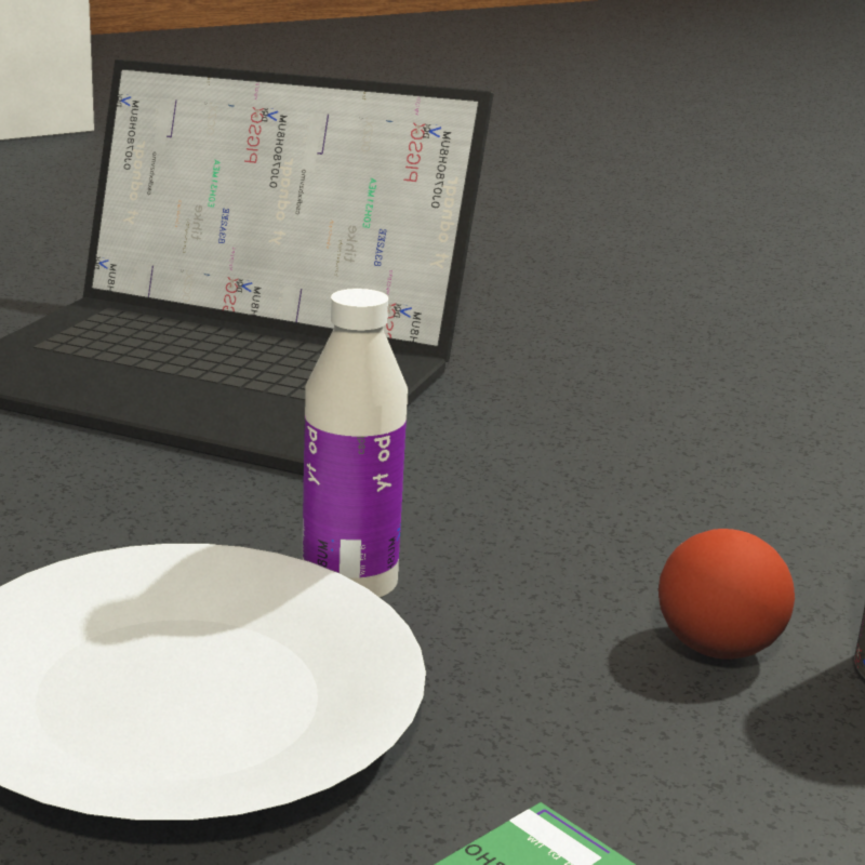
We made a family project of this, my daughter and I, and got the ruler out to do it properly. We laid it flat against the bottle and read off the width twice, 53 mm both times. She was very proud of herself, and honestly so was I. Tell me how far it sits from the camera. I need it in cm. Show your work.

True span: about 5.3 cm (your figure)
Edge pixels: (304, 440), (403, 444)
Span in pixels = sqrt((403 - 304)^2 + (444 - 440)^2) = 99 px
Focal length: about 1410 px
Depth = focal length * true span / span in pixels = 1410 * 5.3 / 99 = 75.5 cm
